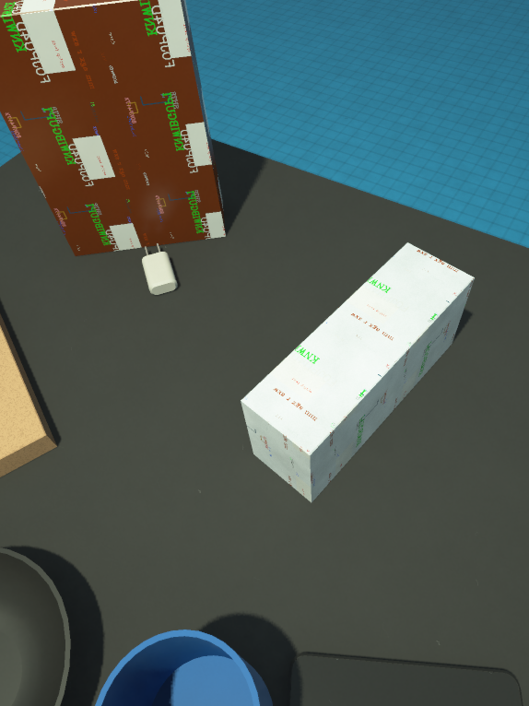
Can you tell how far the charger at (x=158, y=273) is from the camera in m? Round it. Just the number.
0.53

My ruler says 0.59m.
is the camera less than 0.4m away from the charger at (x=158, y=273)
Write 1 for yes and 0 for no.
0

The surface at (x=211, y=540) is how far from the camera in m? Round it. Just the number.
0.44

